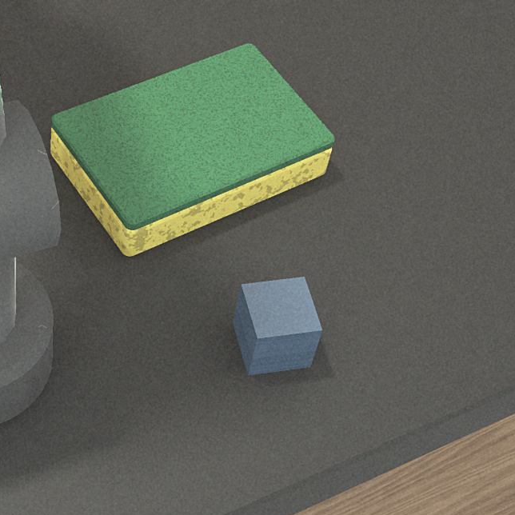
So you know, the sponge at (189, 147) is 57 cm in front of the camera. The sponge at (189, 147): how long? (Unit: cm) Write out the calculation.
Distance from the camera = 57.0 cm, as given
Edges: (78, 191), (299, 97)
Size in pixels = sqrt((299 - 78)^2 + (191 - 97)^2) = 240 px
Focal length: about 1280 px
True size = distance from the camera * size in pixels / focal length = 57.0 * 240 / 1280 = 10.7 cm
